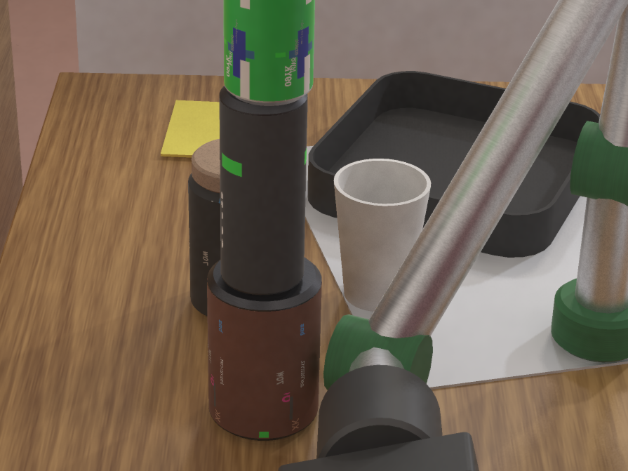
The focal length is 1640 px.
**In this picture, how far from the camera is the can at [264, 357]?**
104.4 cm

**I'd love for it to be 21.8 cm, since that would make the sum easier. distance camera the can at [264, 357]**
104.4 cm

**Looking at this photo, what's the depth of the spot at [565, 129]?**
144.9 cm

